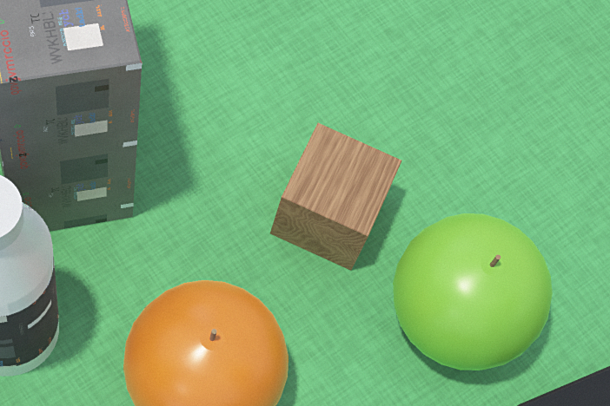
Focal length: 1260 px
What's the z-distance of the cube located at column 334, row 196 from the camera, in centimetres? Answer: 63.8 cm
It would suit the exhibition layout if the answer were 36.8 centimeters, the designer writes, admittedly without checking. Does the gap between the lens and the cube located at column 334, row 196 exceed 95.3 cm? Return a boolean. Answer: False
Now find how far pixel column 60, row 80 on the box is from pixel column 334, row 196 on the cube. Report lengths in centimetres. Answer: 17.1 cm
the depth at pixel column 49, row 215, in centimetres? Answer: 63.9 cm
